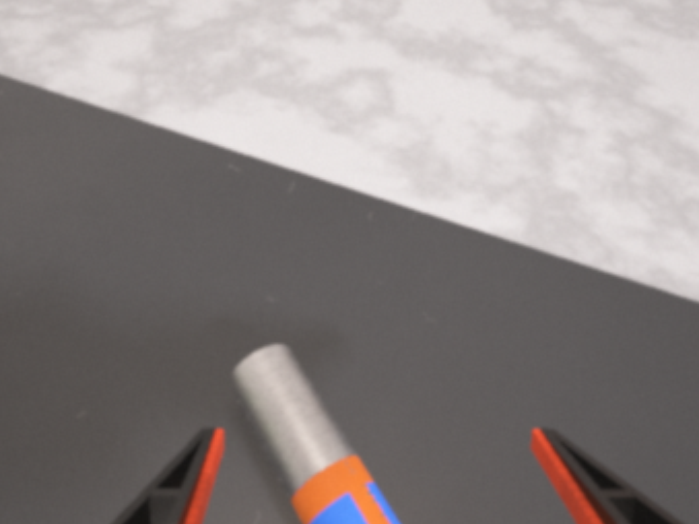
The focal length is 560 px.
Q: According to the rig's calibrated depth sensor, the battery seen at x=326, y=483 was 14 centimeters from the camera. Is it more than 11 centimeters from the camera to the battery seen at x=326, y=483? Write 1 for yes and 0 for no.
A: 1
